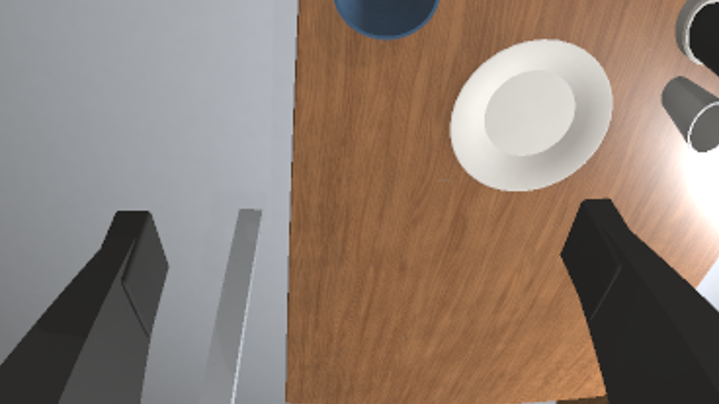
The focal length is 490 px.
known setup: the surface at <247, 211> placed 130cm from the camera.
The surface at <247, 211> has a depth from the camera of 130cm.
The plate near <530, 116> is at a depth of 41.8cm.
